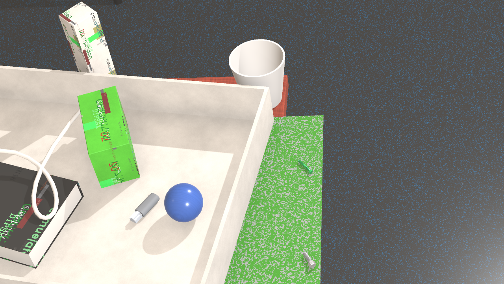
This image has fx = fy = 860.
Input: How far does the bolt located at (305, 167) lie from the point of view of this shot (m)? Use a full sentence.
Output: In camera coordinates, the bolt located at (305, 167) has a depth of 1.31 metres.
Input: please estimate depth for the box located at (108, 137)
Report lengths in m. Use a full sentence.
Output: The z-distance from the camera to the box located at (108, 137) is 1.3 metres.
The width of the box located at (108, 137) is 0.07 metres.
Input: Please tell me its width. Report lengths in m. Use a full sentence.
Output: The width of the box located at (108, 137) is 0.07 metres.
